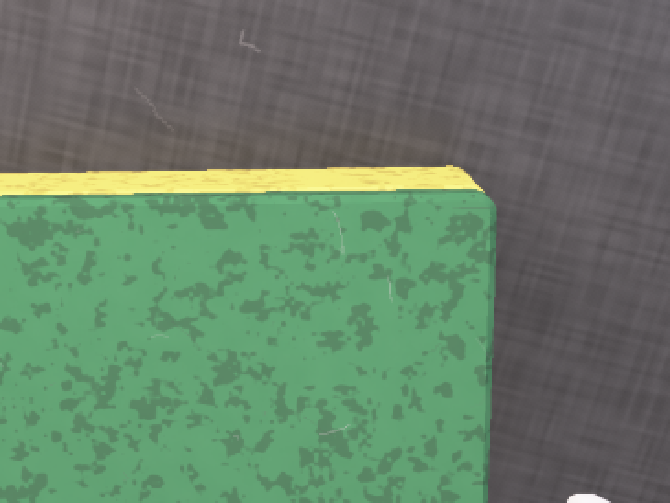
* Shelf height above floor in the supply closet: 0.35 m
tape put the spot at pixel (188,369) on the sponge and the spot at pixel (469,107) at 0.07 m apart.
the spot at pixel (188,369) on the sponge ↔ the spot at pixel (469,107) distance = 0.07 m
